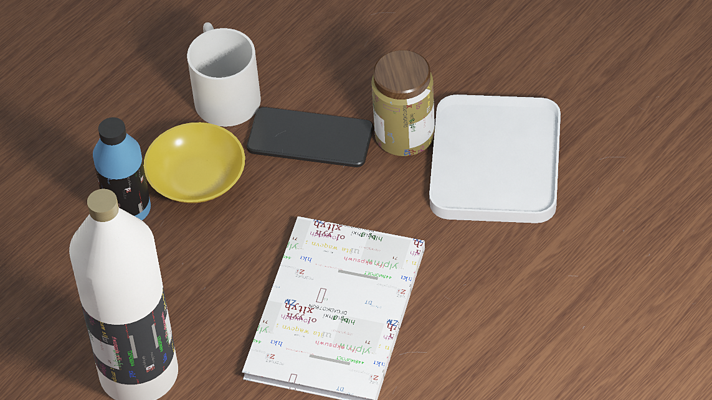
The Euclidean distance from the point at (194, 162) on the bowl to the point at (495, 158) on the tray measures 0.4 m.
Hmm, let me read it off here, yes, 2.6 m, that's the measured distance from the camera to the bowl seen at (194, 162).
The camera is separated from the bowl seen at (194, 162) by 2.6 m.
